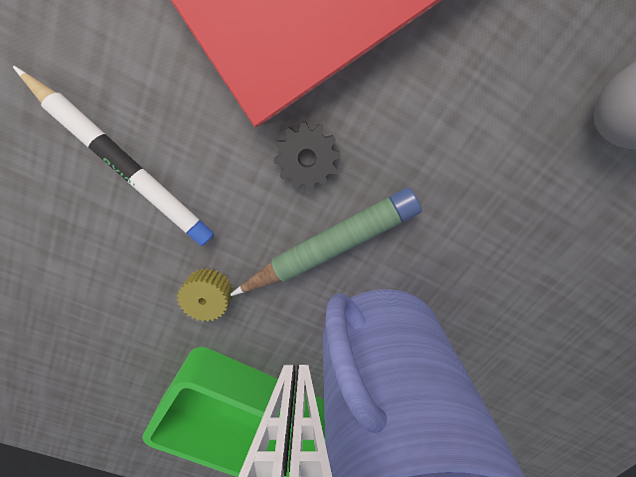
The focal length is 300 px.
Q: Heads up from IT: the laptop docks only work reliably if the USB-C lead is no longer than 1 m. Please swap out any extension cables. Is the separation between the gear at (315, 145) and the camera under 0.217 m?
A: Yes
